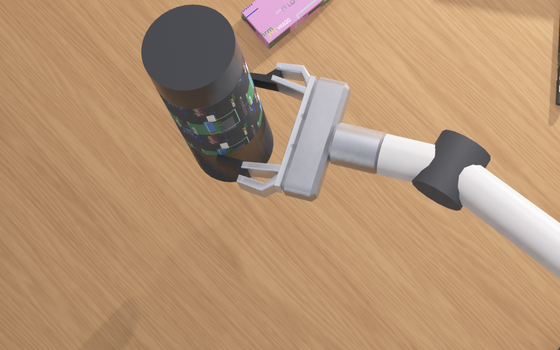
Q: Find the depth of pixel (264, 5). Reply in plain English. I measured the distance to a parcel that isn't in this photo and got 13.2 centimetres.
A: Relative to the camera, pixel (264, 5) sits at a depth of 146.2 centimetres.
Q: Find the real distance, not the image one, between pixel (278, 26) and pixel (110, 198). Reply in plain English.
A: The vector from pixel (278, 26) to pixel (110, 198) has a length of 28.7 centimetres.
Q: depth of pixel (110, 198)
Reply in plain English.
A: The z-distance from the camera to pixel (110, 198) is 144.2 centimetres.
